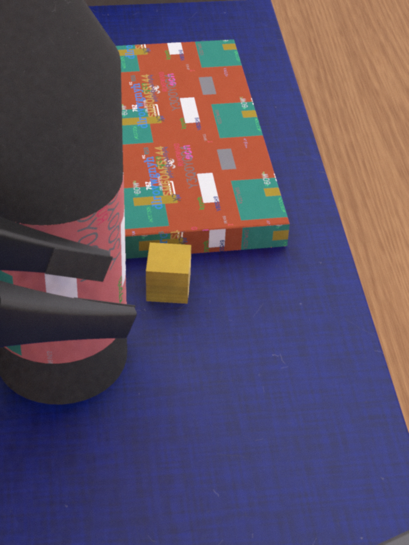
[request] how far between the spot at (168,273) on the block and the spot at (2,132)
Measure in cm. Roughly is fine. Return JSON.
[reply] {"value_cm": 23}
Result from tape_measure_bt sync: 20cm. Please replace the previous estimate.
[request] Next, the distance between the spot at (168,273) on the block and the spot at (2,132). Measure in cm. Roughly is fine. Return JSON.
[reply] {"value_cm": 20}
